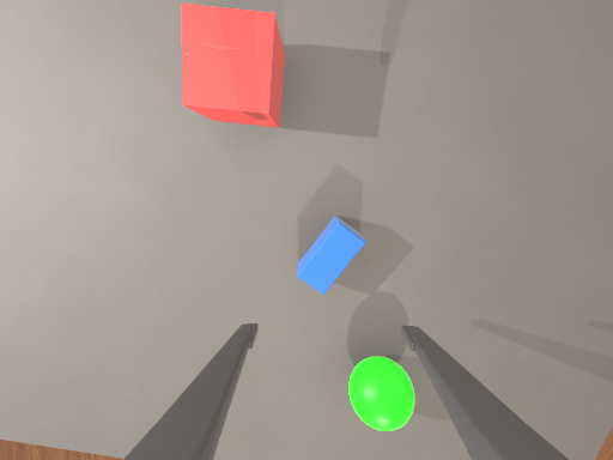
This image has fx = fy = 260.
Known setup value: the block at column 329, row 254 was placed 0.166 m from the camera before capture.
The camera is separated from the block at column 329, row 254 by 0.166 m.
